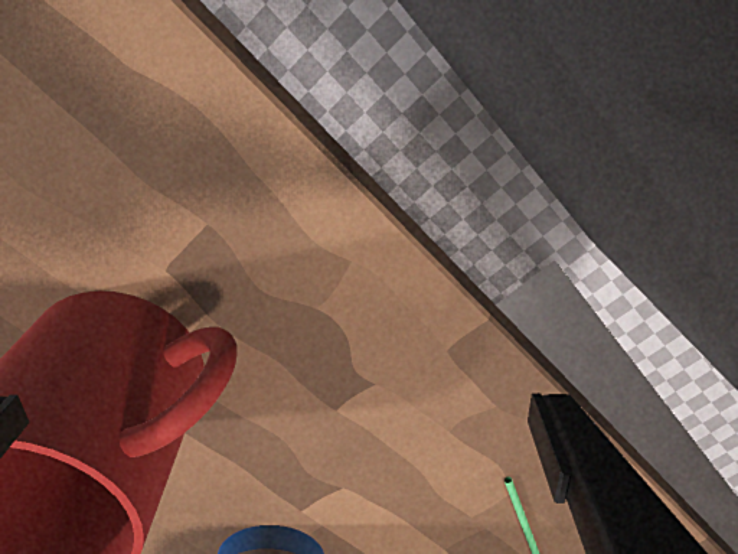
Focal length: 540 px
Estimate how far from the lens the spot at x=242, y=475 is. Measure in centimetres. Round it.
About 29 centimetres.
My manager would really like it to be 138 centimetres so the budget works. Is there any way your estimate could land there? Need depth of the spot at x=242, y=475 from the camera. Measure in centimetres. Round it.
About 29 centimetres.
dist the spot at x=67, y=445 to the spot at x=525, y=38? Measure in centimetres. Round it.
About 30 centimetres.
